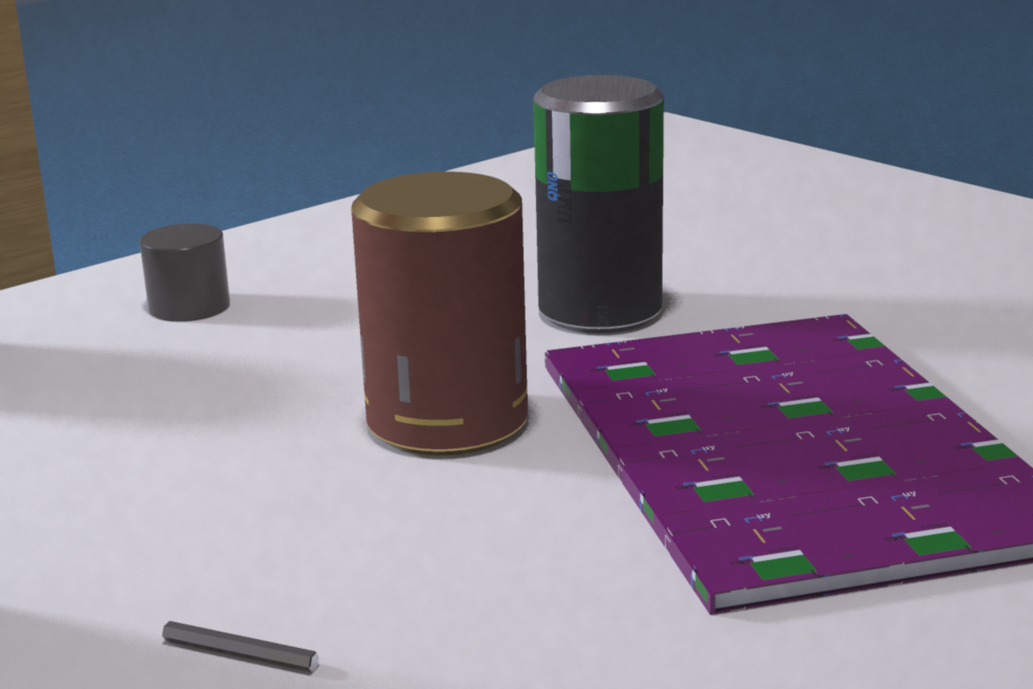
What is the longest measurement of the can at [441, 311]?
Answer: approx. 12.6cm
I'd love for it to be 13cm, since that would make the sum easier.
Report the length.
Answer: approx. 12.6cm
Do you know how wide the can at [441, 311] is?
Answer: approx. 7.2cm
